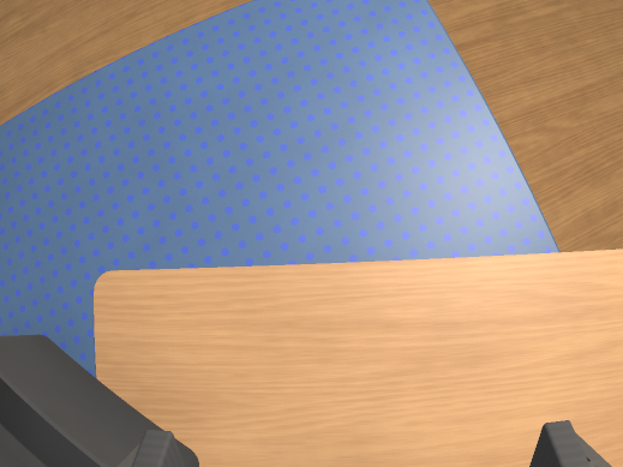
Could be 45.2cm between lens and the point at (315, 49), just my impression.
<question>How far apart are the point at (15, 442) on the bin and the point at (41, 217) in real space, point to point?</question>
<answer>Approx. 13.9cm.</answer>
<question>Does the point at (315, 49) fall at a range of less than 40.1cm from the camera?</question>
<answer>Yes.</answer>
